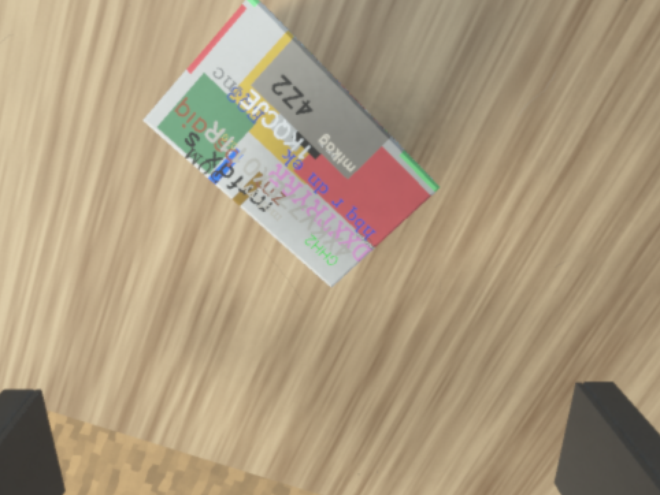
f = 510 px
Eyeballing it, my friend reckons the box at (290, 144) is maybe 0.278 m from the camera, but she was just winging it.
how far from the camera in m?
0.122
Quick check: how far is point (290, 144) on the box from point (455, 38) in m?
0.09
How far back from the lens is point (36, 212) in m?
0.193
